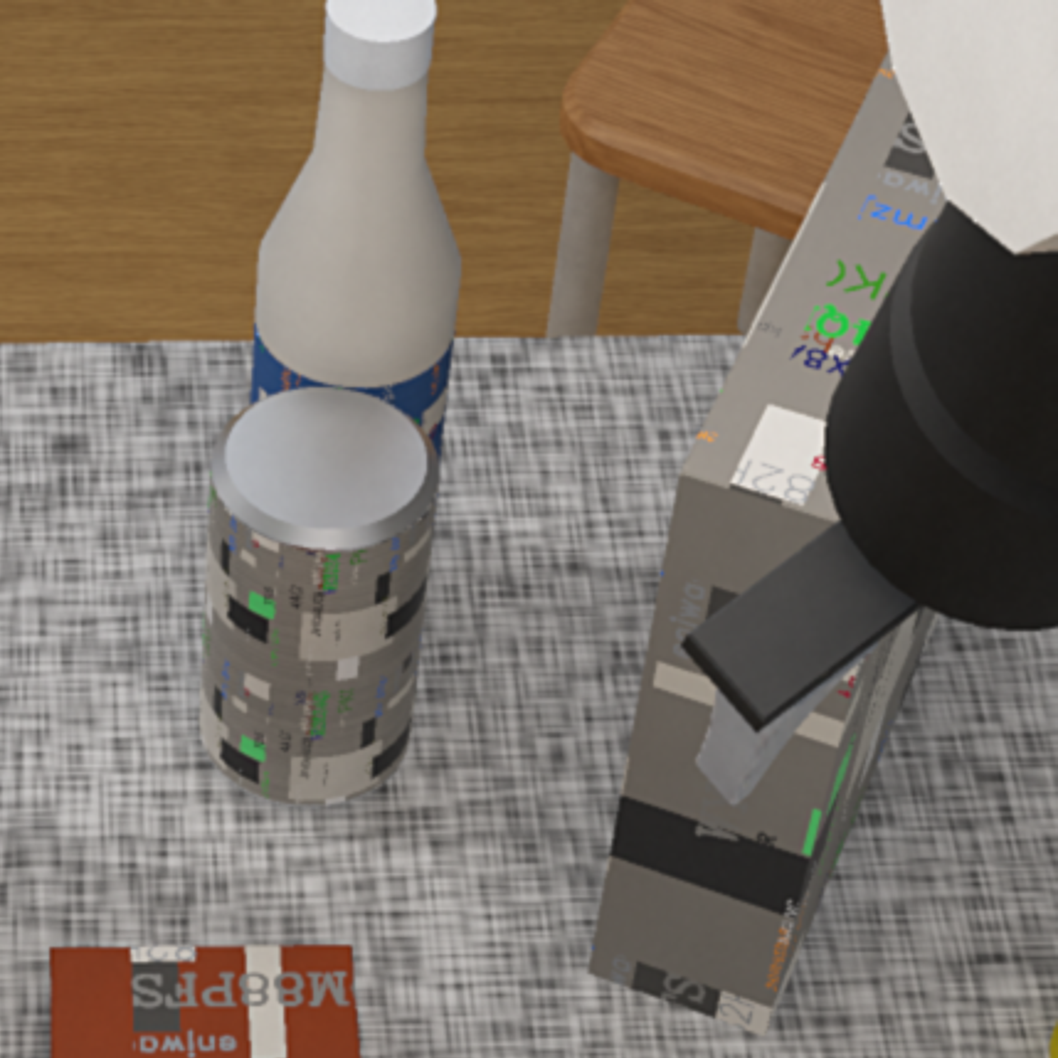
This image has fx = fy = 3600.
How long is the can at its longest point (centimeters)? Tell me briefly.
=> Looks like 13.2 centimetres.
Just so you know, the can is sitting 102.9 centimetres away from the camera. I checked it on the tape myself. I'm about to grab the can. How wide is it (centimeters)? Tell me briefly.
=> 6.4 centimetres
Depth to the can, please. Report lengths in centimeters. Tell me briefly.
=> 102.9 centimetres, going by the figure you gave.
